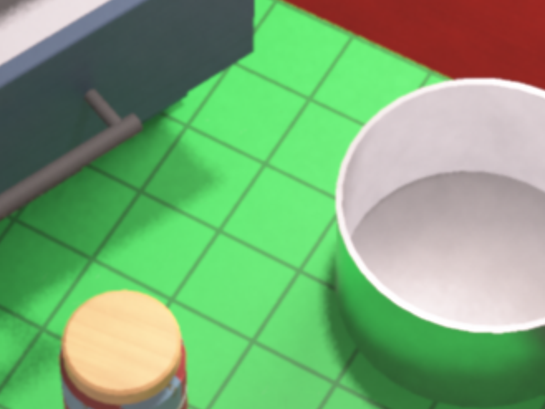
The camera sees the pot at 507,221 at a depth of 1.64 m.
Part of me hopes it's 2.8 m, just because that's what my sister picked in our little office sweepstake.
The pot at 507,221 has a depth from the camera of 1.64 m.
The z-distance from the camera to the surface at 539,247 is 1.63 m.
